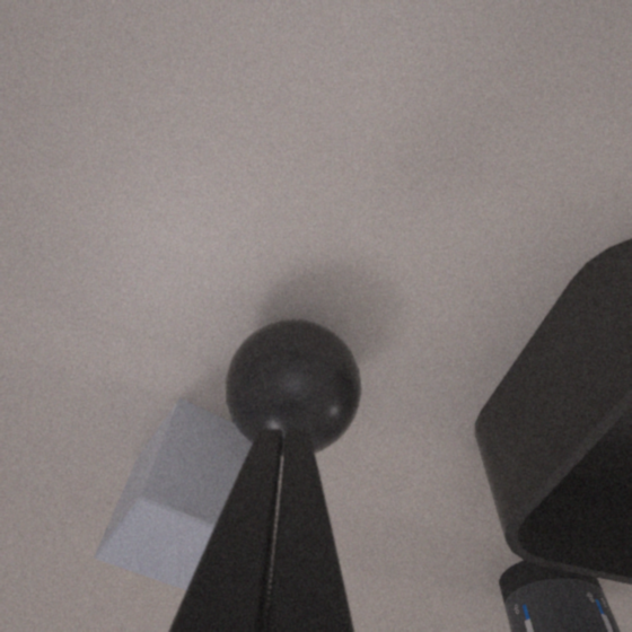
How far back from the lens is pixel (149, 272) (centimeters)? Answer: 20.6
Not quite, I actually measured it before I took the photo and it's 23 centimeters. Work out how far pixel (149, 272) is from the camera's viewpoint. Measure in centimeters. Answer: 23
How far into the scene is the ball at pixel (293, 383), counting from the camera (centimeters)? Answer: 19.4
